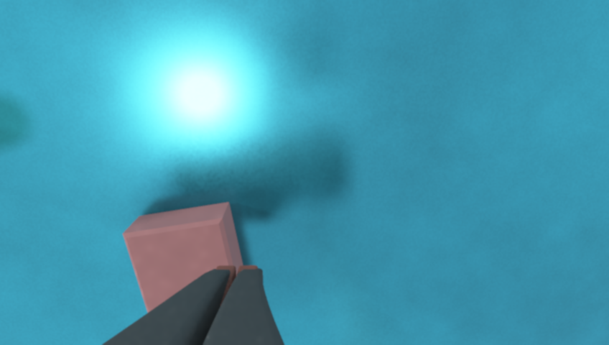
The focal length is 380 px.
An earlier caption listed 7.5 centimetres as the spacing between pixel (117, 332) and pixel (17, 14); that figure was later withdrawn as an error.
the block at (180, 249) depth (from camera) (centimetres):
13
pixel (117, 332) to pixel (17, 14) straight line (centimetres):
12.5
